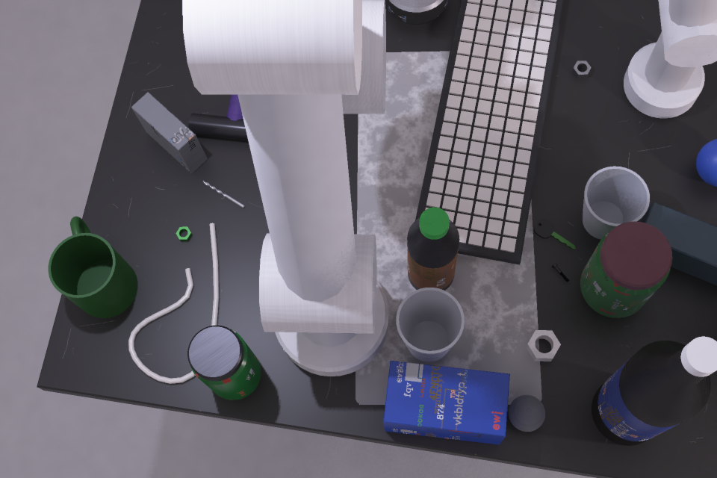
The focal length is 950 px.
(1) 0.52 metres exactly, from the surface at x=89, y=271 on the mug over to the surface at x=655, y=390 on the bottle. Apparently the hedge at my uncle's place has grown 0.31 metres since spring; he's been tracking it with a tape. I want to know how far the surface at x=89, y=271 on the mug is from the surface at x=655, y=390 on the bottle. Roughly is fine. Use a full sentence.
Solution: The segment joining the surface at x=89, y=271 on the mug and the surface at x=655, y=390 on the bottle has a length of 0.52 metres.
